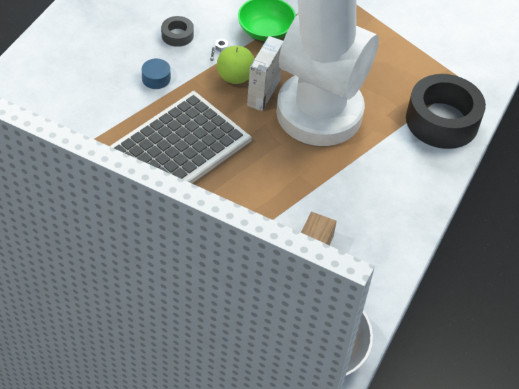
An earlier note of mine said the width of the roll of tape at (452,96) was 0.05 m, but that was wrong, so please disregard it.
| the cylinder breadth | 0.05 m. |
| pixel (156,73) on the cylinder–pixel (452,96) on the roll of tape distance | 0.47 m. |
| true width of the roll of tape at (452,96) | 0.11 m. |
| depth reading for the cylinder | 1.63 m. |
